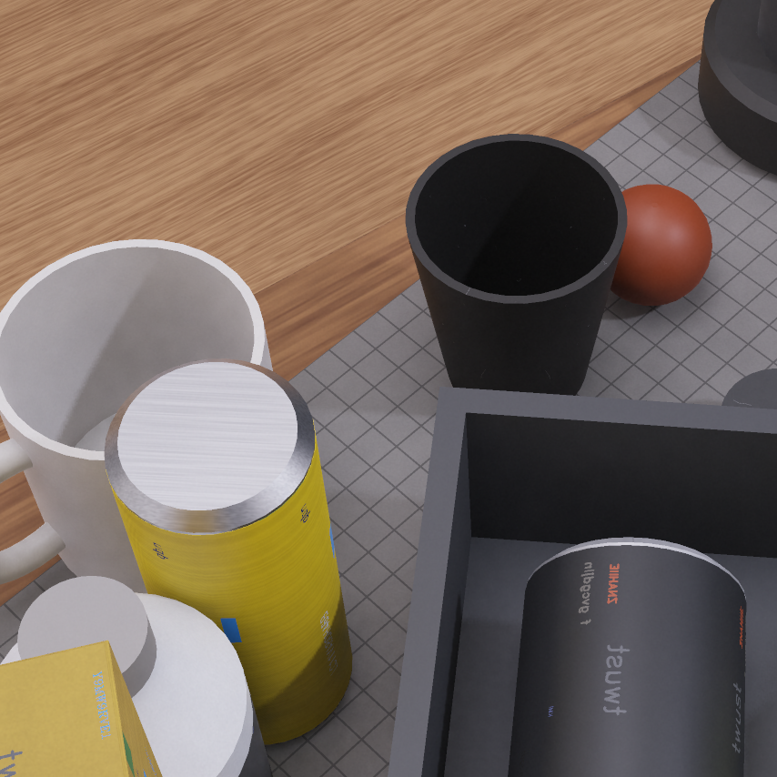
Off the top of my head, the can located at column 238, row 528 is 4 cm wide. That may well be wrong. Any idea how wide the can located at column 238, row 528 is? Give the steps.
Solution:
Distance from the camera: about 48.9 cm
Opposite edges: (145, 583), (329, 520)
Size in the image = sqrt((329 - 145)^2 + (583 - 520)^2) = 194 px
Focal length: about 1850 px
Real size = distance from the camera * size in the image / focal length = 48.9 * 194 / 1850 = 5.1 cm
